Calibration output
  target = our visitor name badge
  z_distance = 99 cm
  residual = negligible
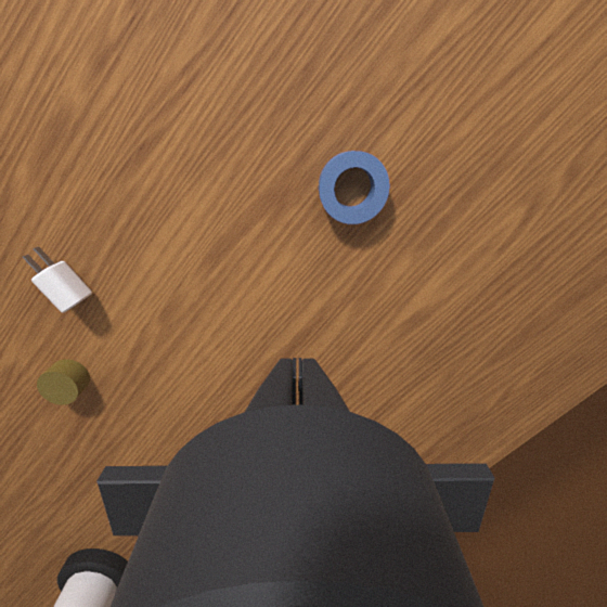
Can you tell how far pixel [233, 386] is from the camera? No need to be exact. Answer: 38 cm
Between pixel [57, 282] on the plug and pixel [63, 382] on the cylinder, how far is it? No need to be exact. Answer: 10 cm
